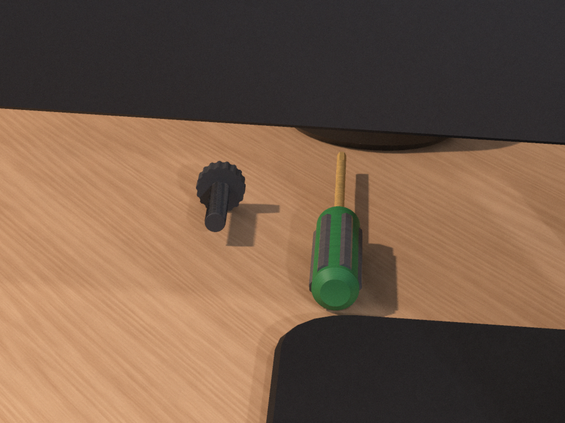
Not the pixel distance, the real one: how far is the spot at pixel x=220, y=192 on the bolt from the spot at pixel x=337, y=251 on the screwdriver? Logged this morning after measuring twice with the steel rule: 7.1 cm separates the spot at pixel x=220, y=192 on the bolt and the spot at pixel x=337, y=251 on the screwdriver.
The direct distance between the spot at pixel x=220, y=192 on the bolt and the spot at pixel x=337, y=251 on the screwdriver works out to 7.1 cm.
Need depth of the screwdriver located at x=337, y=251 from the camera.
Measured from the camera, the screwdriver located at x=337, y=251 is 50.8 cm away.
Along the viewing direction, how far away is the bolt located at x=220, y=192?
The range from the camera to the bolt located at x=220, y=192 is 56 cm.
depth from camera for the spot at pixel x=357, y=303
The camera is separated from the spot at pixel x=357, y=303 by 51 cm.
